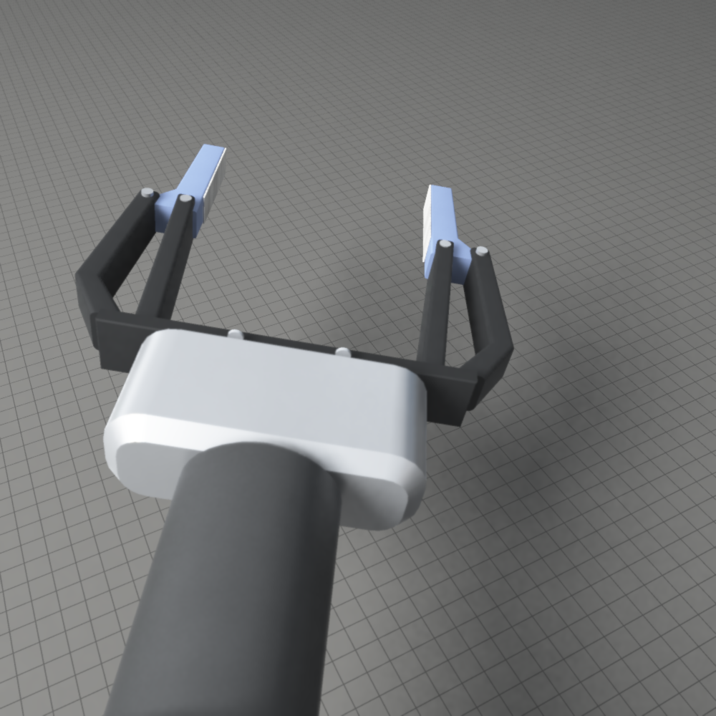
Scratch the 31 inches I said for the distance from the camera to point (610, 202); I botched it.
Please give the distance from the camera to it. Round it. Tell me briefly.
20 inches.
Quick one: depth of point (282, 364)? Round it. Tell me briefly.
Point (282, 364) sits about 9 inches away.
